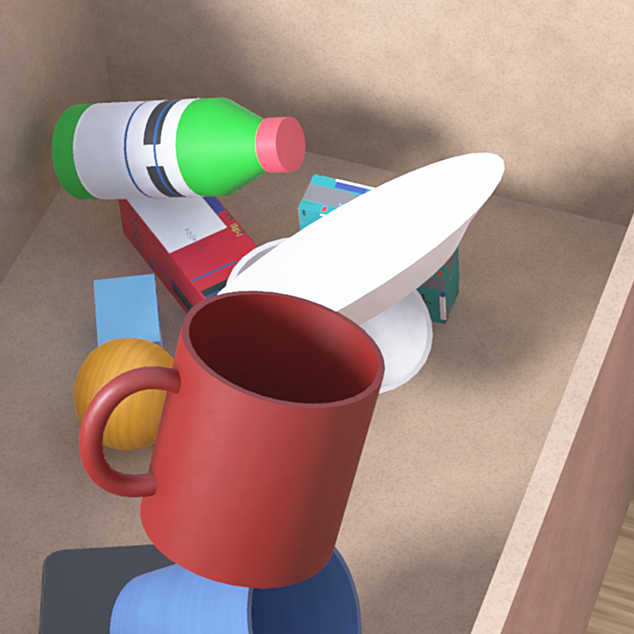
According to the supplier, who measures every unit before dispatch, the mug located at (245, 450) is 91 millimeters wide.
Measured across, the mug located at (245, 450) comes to 91 millimeters.
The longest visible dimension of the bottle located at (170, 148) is 117 millimeters.
